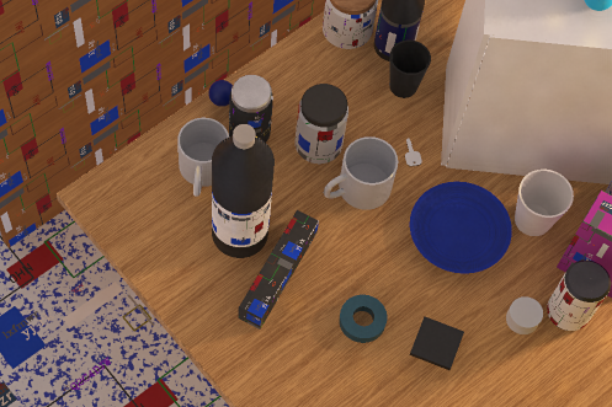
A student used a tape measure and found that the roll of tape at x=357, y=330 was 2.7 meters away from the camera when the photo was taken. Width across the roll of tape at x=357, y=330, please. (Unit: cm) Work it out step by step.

Depth = 270.0 cm (your figure)
Edges: (339, 319), (386, 319)
Span in pixels = 386 - 339 = 47 px
Focal length: about 1340 px
Actual span = depth * span in pixels / focal length = 270.0 * 47 / 1340 = 9.5 cm
